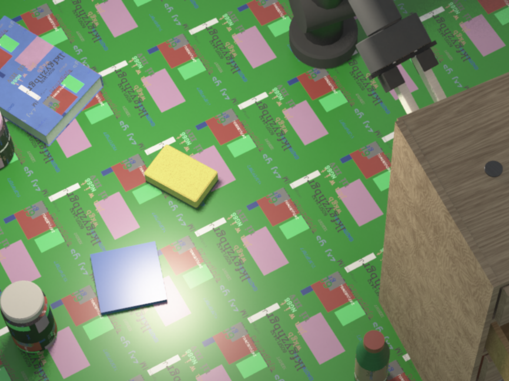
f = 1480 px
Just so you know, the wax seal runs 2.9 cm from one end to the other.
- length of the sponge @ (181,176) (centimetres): 10
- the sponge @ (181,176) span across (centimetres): 7
